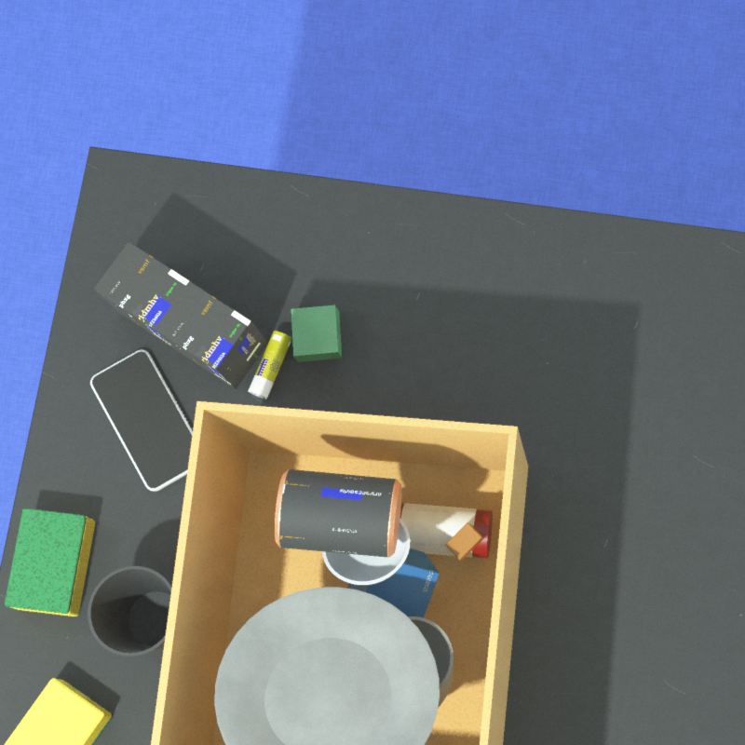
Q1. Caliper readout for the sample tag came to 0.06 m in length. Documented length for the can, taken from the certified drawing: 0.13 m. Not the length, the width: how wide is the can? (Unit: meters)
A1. Approximately 0.08 m.

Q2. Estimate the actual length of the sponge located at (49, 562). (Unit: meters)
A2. Approximately 0.12 m.

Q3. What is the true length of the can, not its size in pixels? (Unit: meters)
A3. 0.13 m.

